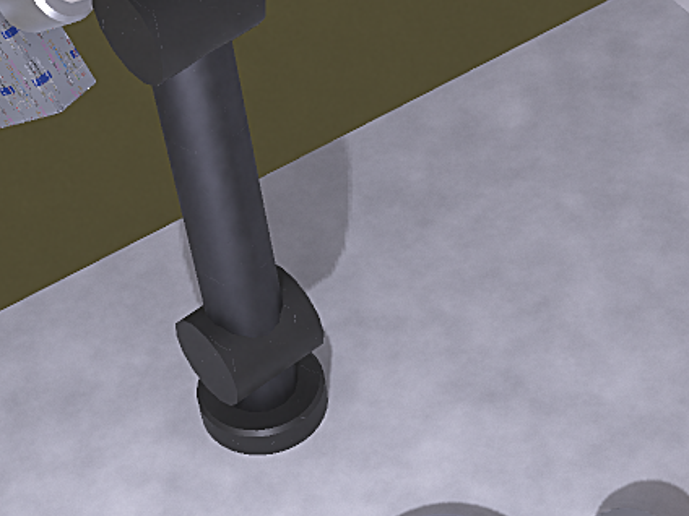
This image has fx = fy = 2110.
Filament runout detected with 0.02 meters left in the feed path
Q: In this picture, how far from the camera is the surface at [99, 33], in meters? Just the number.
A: 3.25
